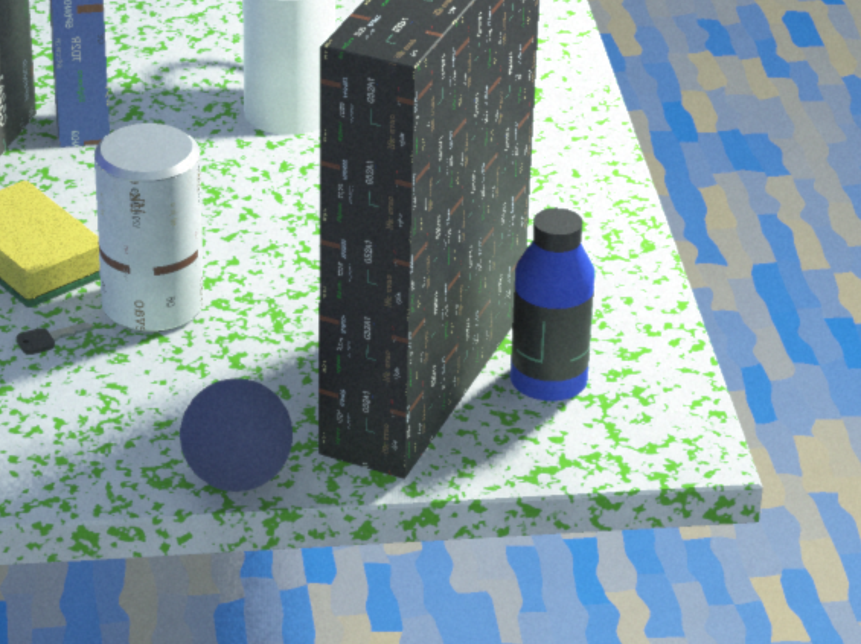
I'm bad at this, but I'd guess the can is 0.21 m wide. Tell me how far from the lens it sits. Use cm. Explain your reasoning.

Physical span: about 6.4 cm
Opposite edges: (98, 228), (200, 226)
Span in the image = sqrt((200 - 98)^2 + (228 - 226)^2) = 102 px
Focal length: about 2770 px
Distance from the camera = focal length * physical span / span in the image = 2770 * 6.4 / 102 = 173.8 cm
